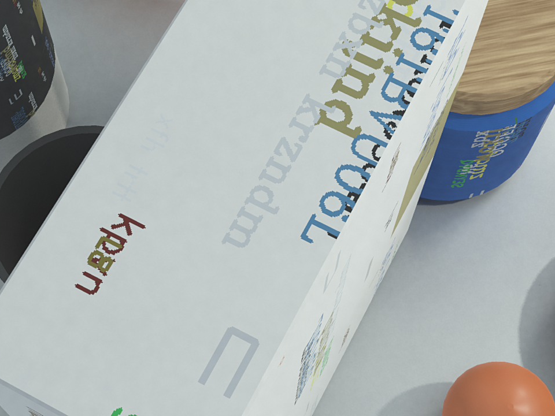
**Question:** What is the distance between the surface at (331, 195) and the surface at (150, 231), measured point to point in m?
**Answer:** 0.04 m

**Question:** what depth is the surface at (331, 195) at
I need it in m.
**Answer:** 0.257 m

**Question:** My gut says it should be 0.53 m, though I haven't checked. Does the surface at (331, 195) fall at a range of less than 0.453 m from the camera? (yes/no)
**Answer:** yes

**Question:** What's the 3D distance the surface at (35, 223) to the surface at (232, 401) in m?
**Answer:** 0.221 m

